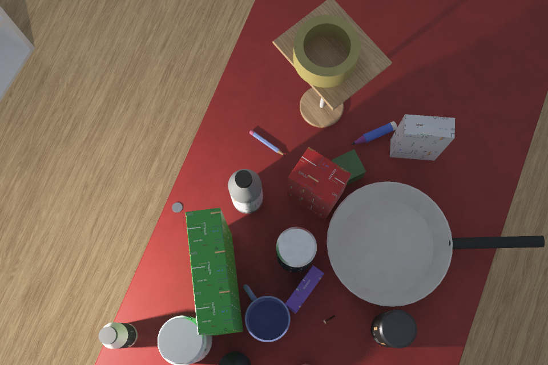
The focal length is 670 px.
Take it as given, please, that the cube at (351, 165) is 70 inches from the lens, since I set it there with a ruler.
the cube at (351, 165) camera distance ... 70 inches
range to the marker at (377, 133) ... 73 inches
